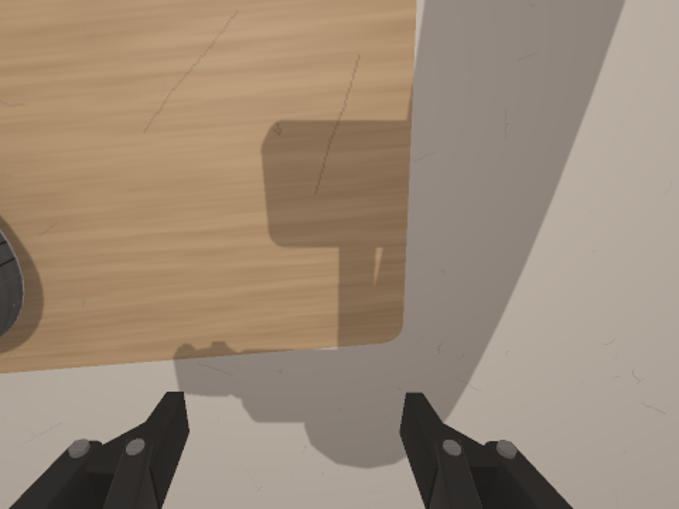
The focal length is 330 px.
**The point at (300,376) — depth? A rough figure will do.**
16 centimeters.

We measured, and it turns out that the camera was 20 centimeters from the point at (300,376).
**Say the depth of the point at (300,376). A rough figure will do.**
20 centimeters.

